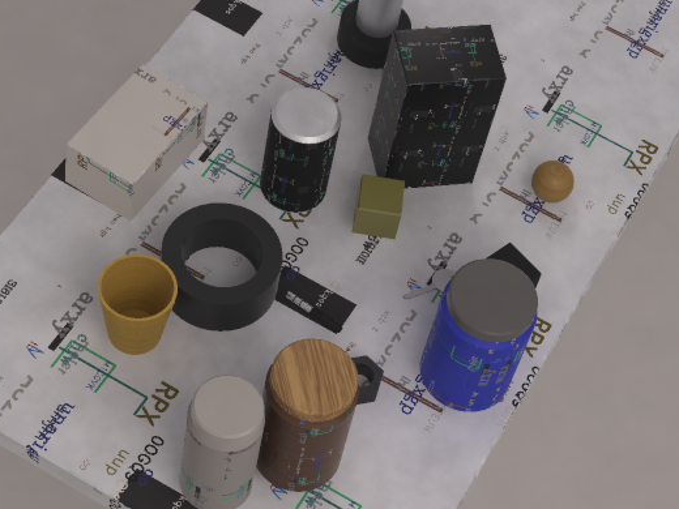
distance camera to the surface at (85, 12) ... 2.8 meters
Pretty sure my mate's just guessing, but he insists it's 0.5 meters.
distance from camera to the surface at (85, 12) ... 2.8 meters
